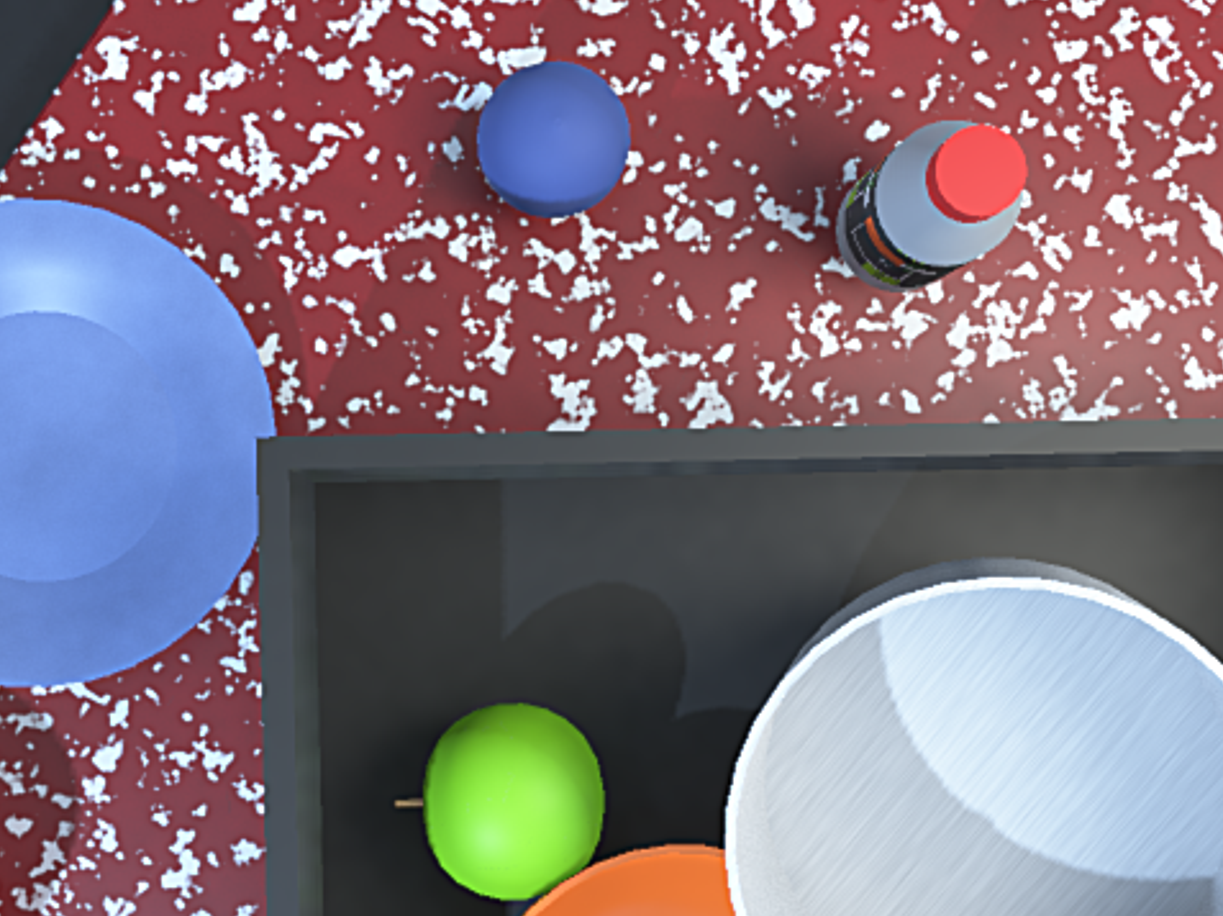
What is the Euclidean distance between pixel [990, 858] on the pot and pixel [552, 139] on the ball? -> Somewhere around 30 cm.
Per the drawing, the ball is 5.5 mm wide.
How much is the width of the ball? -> About 5.5 cm, going by the photo. Is 5.5 mm a typo?
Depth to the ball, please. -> The depth is 66.5 cm.
